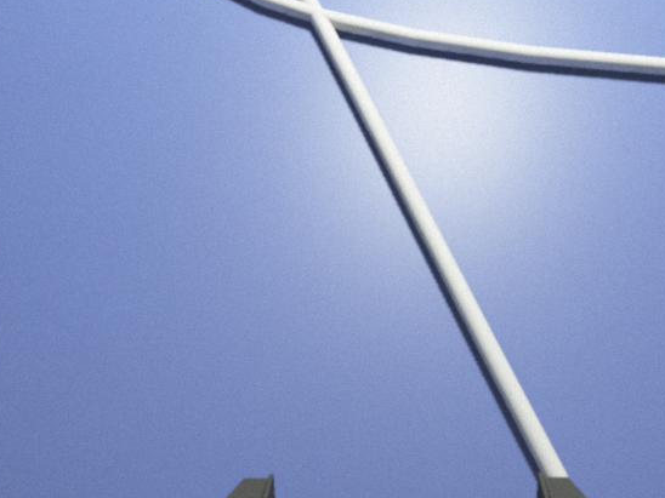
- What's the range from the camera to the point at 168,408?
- Roughly 196 mm from the viewpoint.
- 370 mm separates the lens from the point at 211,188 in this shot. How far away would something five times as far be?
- That would be 1850 mm.
